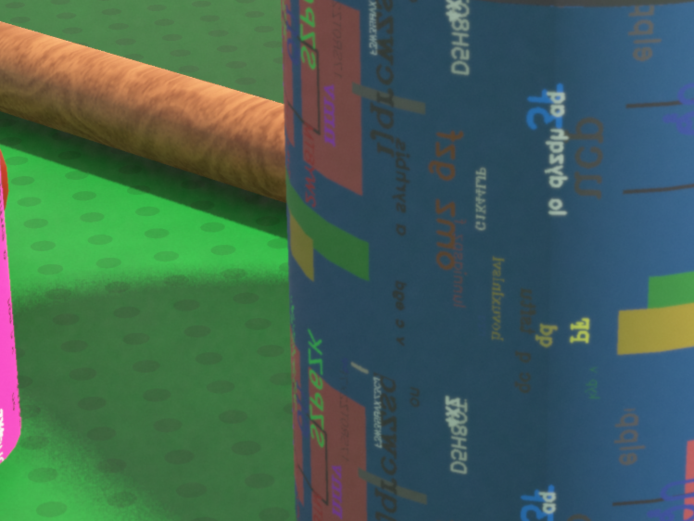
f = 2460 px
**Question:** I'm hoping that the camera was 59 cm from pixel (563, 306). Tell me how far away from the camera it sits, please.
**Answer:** around 34.1 cm

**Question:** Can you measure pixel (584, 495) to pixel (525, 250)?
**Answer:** around 3.9 cm

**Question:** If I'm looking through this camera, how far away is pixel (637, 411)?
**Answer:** around 34.8 cm

